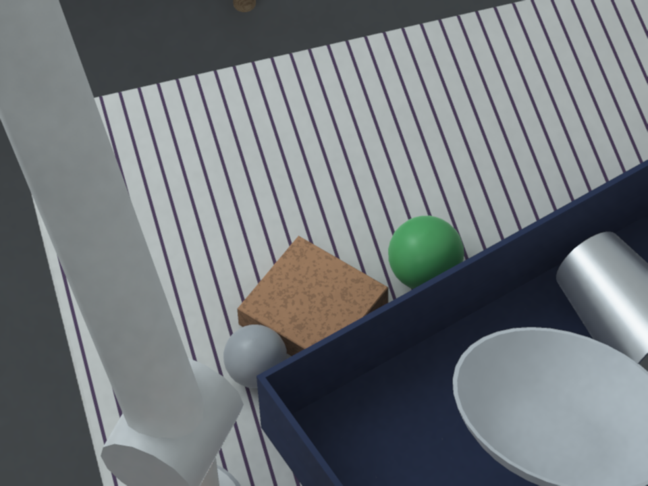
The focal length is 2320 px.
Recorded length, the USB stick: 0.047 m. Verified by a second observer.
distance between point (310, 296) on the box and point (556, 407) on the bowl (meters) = 0.21
